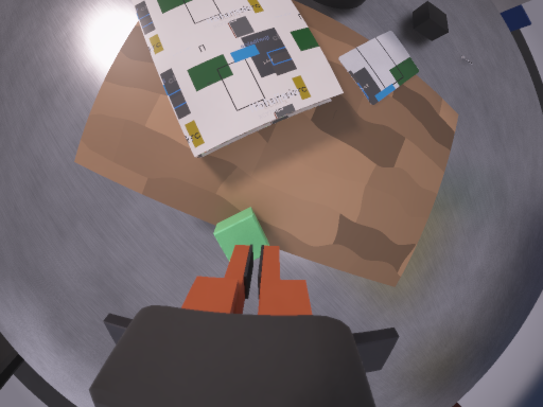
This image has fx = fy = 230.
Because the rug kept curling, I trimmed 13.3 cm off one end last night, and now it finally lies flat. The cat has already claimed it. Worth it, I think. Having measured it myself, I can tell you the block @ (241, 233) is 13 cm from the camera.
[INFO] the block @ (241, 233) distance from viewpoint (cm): 13
